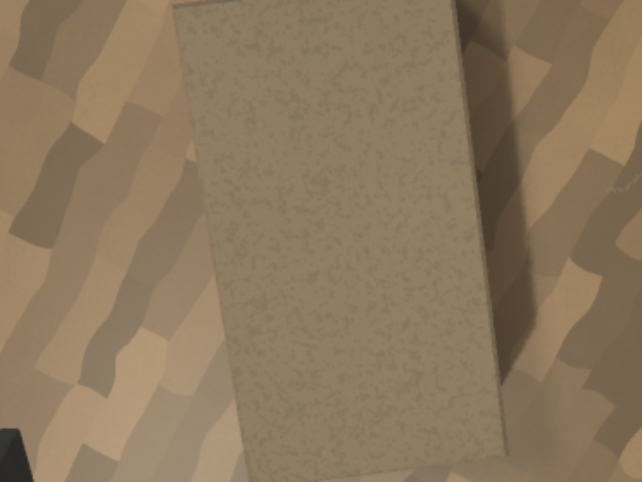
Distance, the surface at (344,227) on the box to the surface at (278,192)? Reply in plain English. I'd say 13 mm.
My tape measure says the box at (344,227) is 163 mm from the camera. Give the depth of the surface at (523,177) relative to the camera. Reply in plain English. That's 188 mm.
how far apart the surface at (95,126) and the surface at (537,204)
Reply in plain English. It comes to 90 mm.
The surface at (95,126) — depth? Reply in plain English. It's 195 mm away.
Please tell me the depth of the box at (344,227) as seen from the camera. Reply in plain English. The camera is 163 mm from the box at (344,227).
